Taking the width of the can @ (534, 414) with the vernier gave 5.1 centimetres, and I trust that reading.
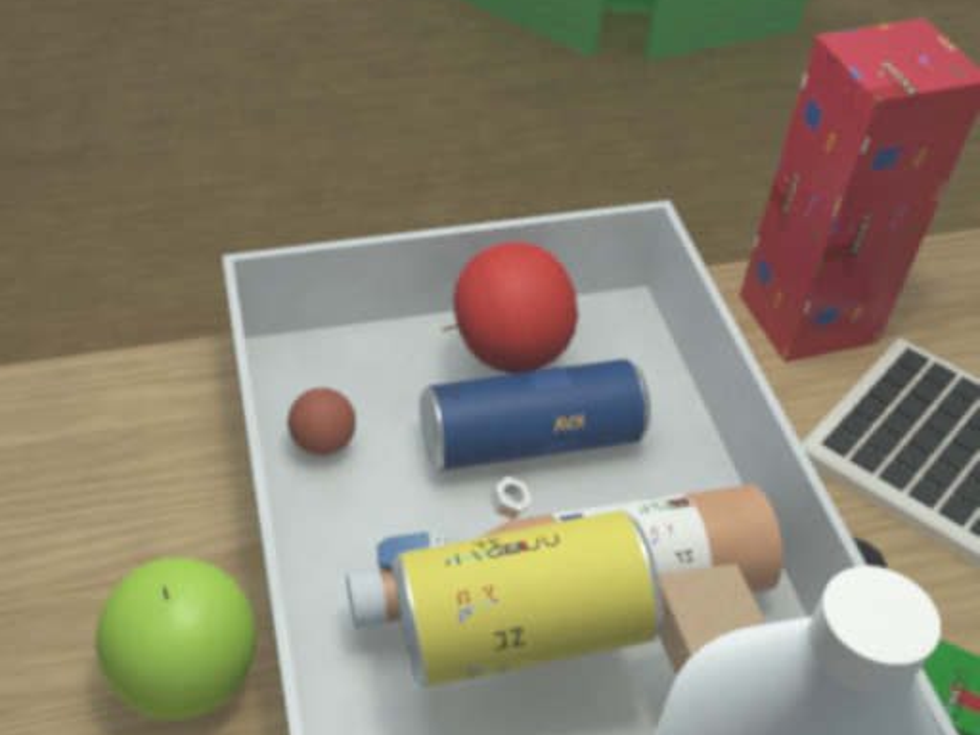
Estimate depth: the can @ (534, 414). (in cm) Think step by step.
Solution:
Actual size ≈ 5.1 cm, as given
Endpoints: (529, 373), (541, 456)
Apparent size = √((541 − 529)² + (456 − 373)²) = 84 px
Focal length ≈ 1210 px
Depth = focal length × actual size ÷ apparent size = 1210 × 5.1 ÷ 84 = 73.5 cm
